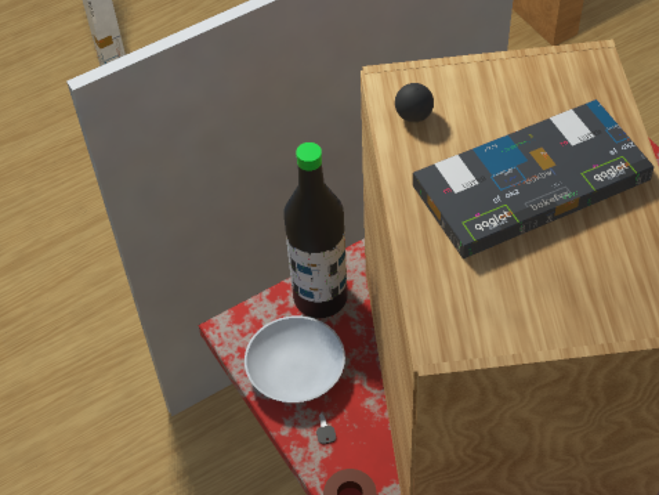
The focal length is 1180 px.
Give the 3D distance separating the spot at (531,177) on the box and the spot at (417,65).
0.7ft
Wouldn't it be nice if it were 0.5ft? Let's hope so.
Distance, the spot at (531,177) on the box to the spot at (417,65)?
0.7ft
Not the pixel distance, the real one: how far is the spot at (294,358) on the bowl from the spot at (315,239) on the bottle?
0.6ft
